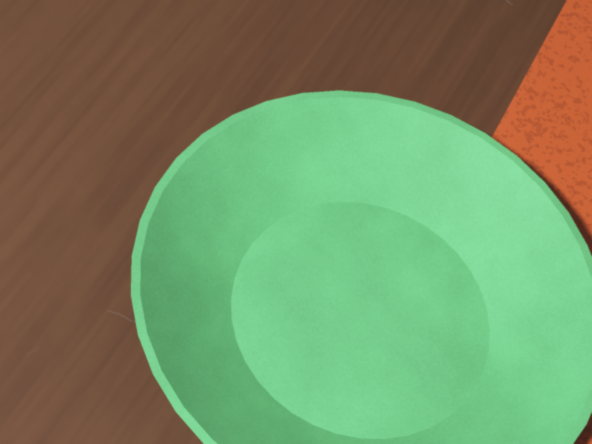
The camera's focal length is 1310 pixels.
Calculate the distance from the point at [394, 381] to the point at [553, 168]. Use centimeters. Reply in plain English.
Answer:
Around 12.1 cm, point to point.
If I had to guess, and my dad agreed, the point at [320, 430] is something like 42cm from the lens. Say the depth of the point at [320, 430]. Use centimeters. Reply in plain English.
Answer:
Depth: 43.4 cm.
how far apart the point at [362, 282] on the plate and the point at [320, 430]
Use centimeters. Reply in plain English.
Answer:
Straight line: 6 cm.
